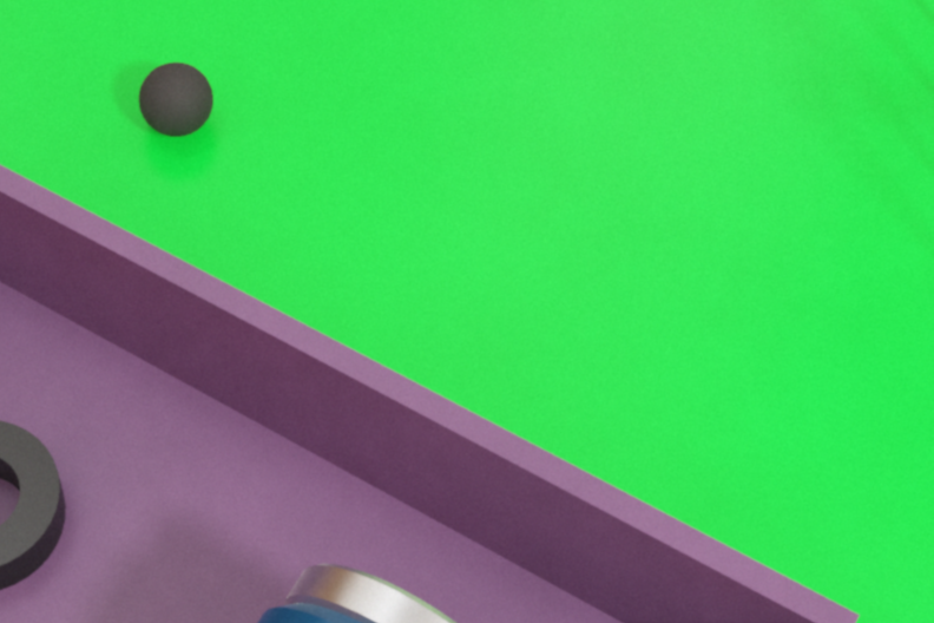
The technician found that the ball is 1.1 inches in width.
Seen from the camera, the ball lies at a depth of 27 inches.
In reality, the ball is 1.1 inches wide.
